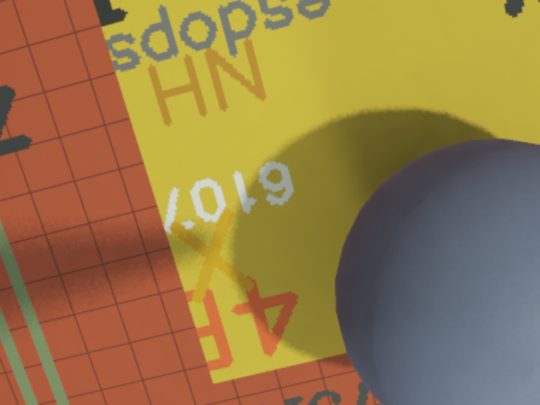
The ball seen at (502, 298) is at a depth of 0.178 meters.
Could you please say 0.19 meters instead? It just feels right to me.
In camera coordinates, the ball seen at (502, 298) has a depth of 0.178 meters.
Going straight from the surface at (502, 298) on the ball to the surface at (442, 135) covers 0.064 meters.
